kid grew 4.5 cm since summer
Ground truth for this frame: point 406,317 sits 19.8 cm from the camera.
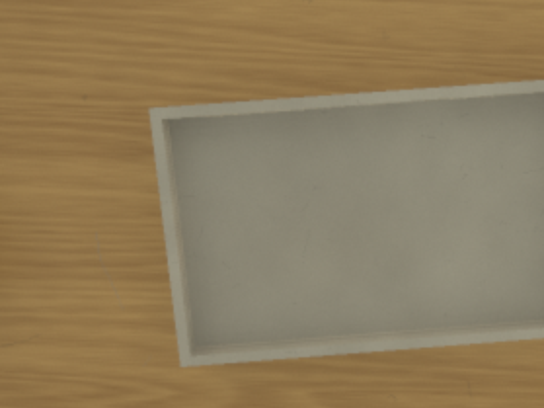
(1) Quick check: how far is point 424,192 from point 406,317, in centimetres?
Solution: 4.5 cm
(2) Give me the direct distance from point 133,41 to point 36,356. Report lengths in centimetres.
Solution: 11.6 cm
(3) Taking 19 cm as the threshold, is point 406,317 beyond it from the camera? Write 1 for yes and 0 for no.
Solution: 1
